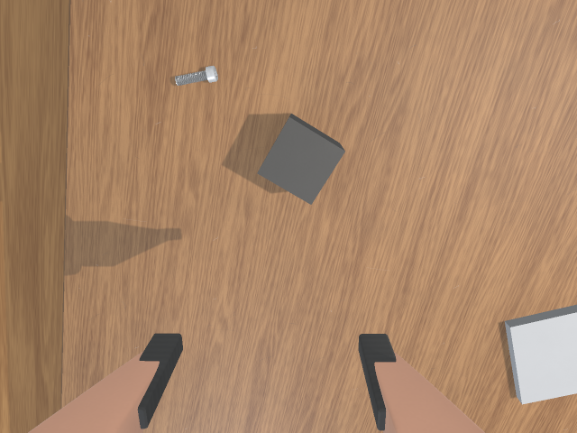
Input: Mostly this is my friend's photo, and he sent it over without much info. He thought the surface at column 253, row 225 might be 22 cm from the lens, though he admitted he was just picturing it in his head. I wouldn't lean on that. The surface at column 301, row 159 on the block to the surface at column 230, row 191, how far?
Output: approx 6.8 cm
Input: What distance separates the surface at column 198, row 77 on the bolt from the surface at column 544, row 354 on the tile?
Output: 31.4 cm or so.
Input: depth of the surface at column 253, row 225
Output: The surface at column 253, row 225 sits about 27.6 cm away.
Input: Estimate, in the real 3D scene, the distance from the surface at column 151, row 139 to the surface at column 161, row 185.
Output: They're about 3.2 cm apart.
